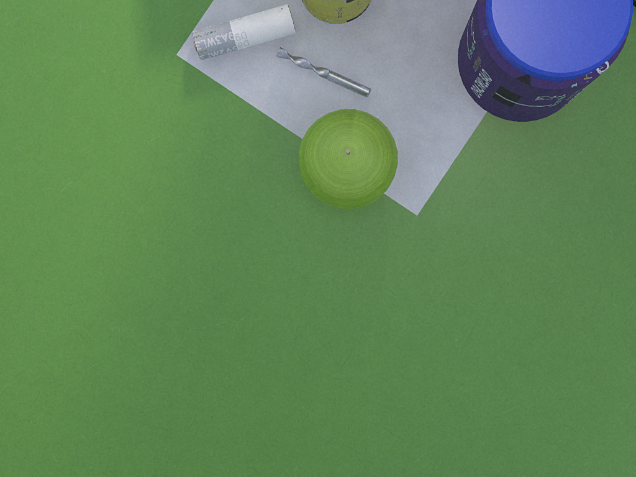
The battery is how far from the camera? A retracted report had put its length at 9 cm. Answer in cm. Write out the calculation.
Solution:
Actual size ≈ 7.0 cm
Edges: (194, 46), (291, 18)
Size in pixels = sqrt((291 - 194)^2 + (46 - 18)^2) = 101 px
Focal length ≈ 1050 px
Depth = focal length * actual size / size in pixels = 1050 * 7.0 / 101 = 72.8 cm
